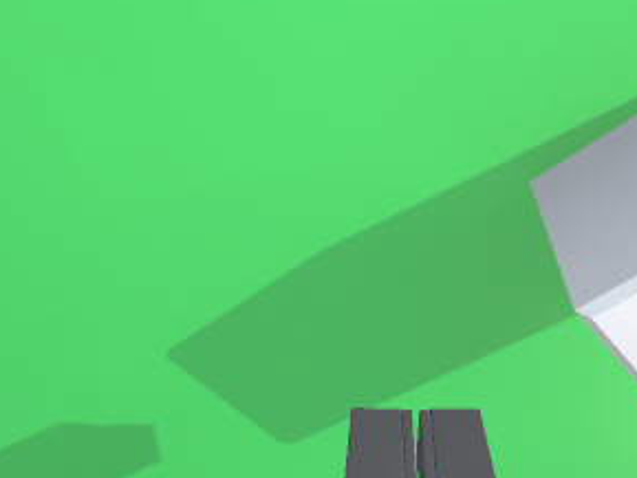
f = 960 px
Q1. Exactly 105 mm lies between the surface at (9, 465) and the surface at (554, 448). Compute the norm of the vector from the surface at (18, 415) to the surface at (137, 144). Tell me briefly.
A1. 64 mm

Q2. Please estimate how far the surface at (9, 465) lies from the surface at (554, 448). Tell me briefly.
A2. From what you told me, 105 mm.

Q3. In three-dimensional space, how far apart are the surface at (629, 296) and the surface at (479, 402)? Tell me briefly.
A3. 63 mm

